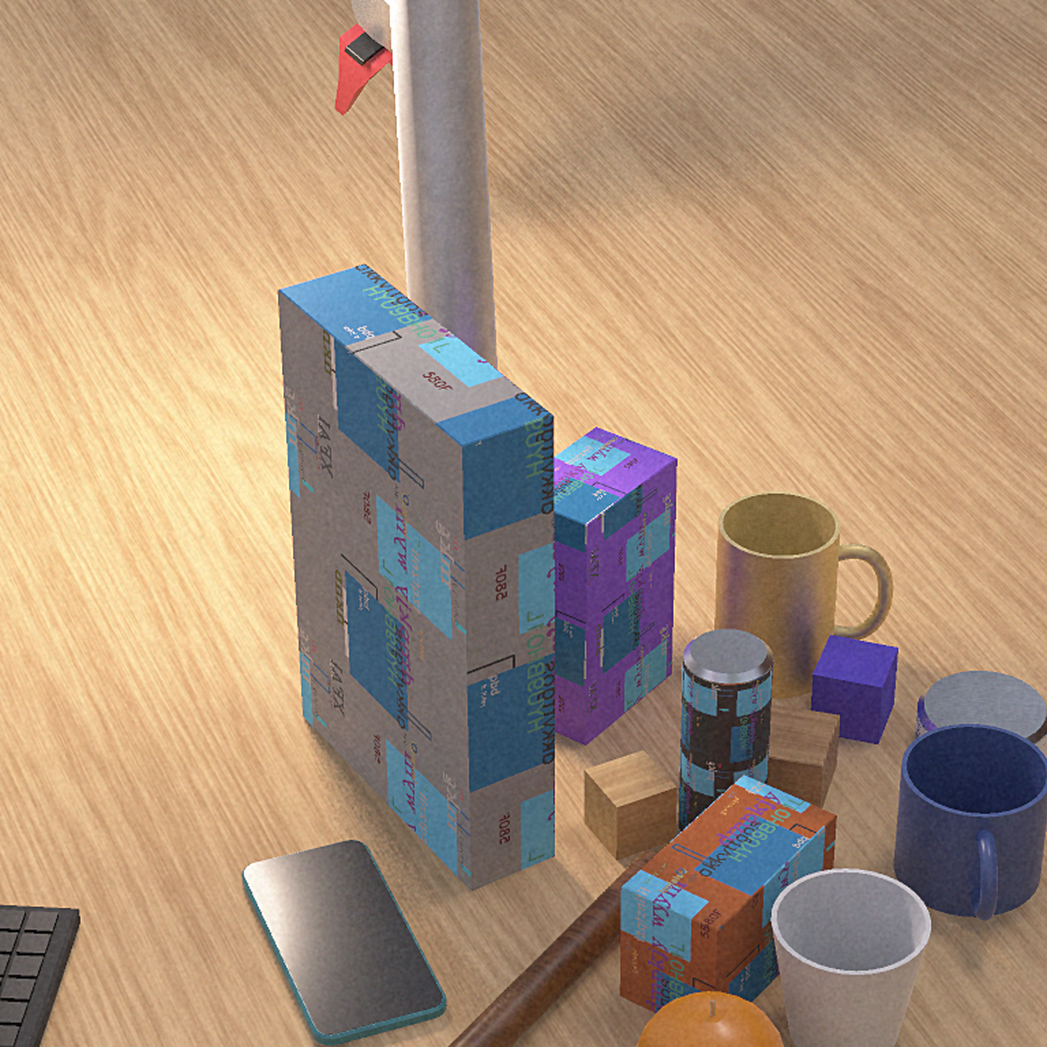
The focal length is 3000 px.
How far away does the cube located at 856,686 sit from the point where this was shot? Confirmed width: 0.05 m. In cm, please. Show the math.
Actual span = 5.0 cm (from the question)
Endpoints: (813, 682), (893, 696)
Span in the image = √((893 - 813)² + (696 - 682)²) = 81 px
Distance = focal length · actual span / span in the image = 3000 · 5.0 / 81 = 185.2 cm
